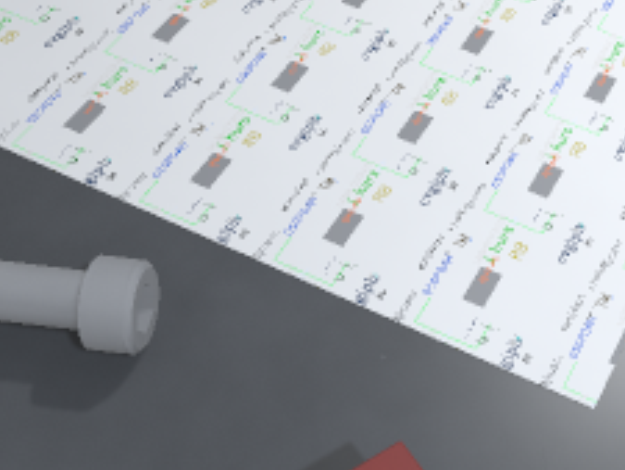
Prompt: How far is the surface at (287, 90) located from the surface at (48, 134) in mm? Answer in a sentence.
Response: Between the surface at (287, 90) and the surface at (48, 134), the distance is 91 millimetres.

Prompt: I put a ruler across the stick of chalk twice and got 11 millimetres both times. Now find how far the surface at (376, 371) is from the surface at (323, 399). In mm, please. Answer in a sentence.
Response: A straight line from the surface at (323, 399) to the surface at (376, 371) would be 20 millimetres long.

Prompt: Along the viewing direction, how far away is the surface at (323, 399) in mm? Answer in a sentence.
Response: The depth of the surface at (323, 399) is 366 millimetres.

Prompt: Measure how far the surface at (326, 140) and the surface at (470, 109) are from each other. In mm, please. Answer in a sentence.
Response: The vector from the surface at (326, 140) to the surface at (470, 109) has a length of 59 millimetres.

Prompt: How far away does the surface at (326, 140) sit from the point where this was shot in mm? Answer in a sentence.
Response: Along the camera's viewing axis, the surface at (326, 140) is 435 millimetres out.

